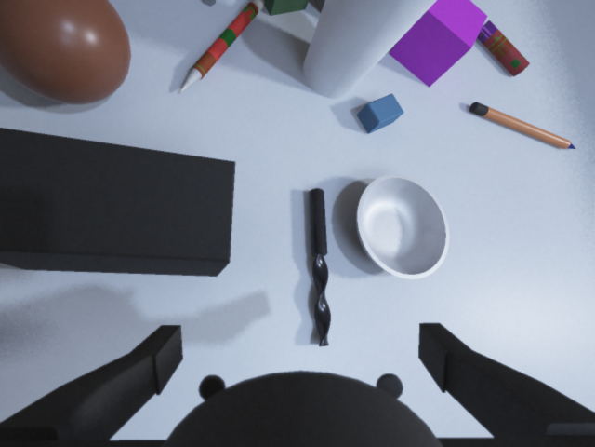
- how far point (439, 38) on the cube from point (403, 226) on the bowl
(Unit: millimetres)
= 165
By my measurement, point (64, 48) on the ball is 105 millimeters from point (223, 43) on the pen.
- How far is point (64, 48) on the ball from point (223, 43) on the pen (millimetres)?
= 105
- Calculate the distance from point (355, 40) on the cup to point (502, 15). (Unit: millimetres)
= 283
